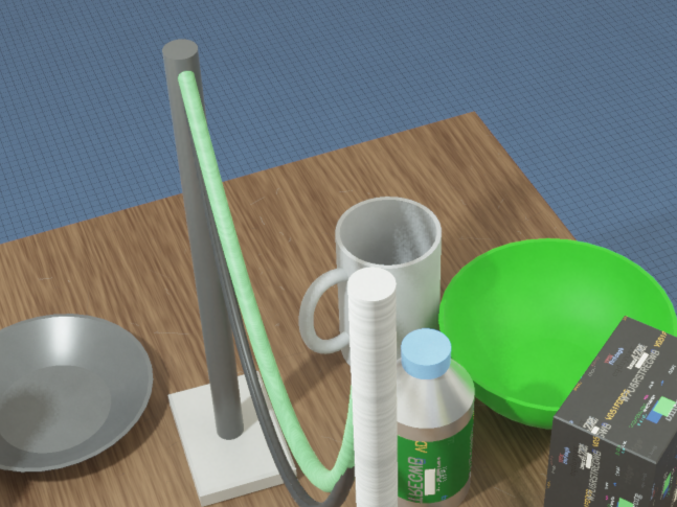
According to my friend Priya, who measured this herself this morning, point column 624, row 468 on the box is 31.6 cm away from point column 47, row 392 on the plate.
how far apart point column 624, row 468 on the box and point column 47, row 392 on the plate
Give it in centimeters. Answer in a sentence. The straight-line distance between point column 624, row 468 on the box and point column 47, row 392 on the plate is 31.6 cm.
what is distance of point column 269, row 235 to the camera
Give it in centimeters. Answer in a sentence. The camera sees point column 269, row 235 at a depth of 81 cm.
